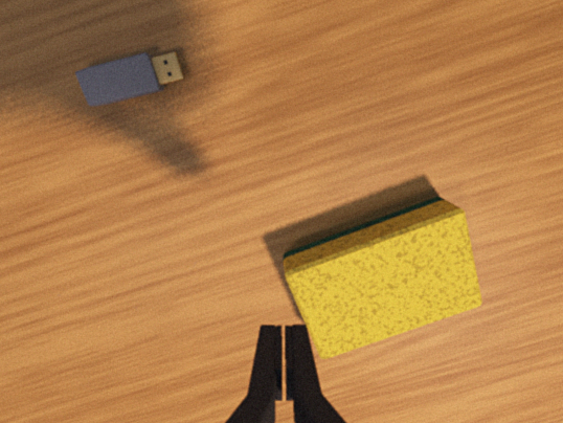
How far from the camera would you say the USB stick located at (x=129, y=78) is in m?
0.154m
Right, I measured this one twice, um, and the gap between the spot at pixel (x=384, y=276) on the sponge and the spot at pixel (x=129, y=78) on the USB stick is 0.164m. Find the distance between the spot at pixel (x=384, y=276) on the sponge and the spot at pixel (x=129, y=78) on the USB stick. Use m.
0.164m
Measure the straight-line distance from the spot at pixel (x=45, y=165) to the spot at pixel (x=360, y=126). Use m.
0.171m
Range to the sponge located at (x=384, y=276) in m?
0.178m
